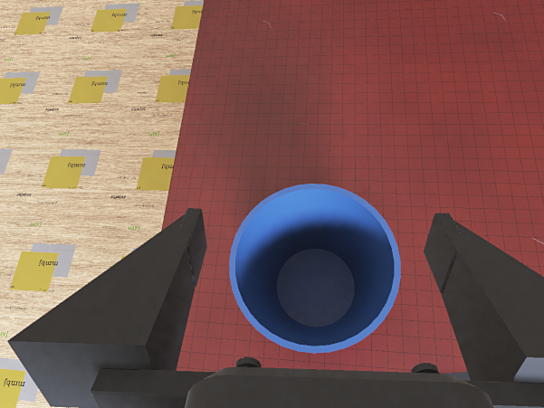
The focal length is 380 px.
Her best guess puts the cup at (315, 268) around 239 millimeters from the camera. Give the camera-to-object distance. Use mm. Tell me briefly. Maybe 267 millimeters.
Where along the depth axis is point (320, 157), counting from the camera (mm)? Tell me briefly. Roughly 302 millimeters from the viewpoint.
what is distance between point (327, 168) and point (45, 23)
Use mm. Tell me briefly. Just about 1879 millimeters.
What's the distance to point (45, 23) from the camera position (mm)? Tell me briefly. Around 1673 millimeters.
